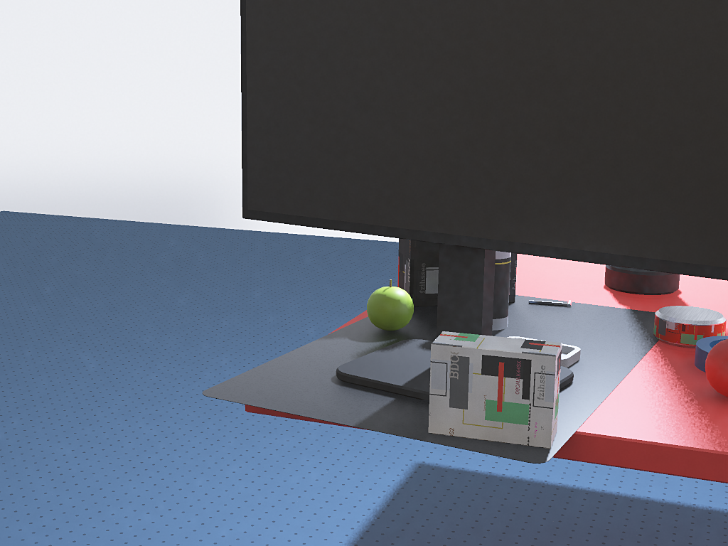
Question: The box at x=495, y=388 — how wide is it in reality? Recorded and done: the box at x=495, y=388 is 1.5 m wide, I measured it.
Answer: 1.5 m can't be right. It looks like about 0.115 m.

